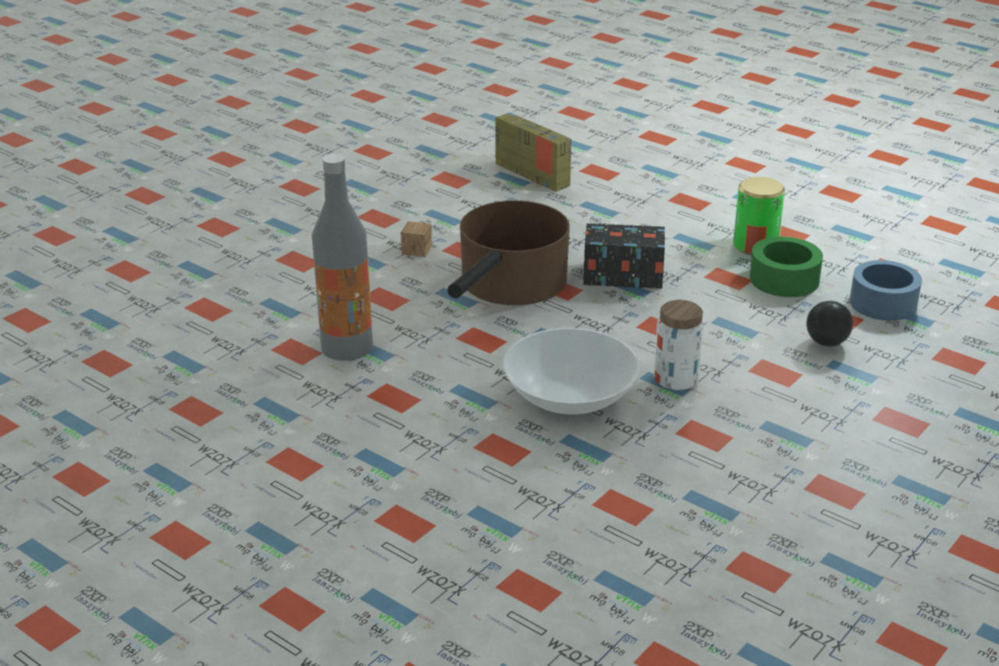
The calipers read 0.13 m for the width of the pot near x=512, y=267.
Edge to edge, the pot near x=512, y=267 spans 0.13 m.
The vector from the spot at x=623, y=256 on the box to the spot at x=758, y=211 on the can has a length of 0.19 m.
